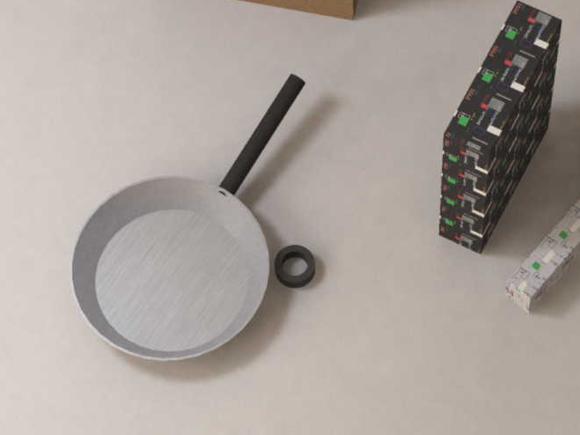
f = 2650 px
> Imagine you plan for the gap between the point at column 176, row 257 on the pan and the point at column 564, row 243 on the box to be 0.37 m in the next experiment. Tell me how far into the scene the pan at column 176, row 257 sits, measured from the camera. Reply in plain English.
The range from the camera to the pan at column 176, row 257 is 3.23 m.
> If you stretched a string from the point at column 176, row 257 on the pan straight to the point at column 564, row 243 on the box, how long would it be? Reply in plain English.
Measured point to point, the point at column 176, row 257 on the pan and the point at column 564, row 243 on the box are 0.47 m apart.
